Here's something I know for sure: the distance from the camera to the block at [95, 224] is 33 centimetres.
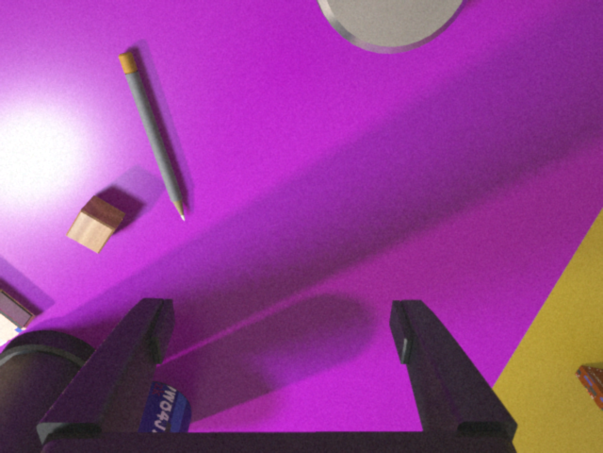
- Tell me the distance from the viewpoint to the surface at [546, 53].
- 30.5 centimetres
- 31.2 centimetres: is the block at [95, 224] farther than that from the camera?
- yep
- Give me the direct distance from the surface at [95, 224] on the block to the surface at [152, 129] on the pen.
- 8 centimetres
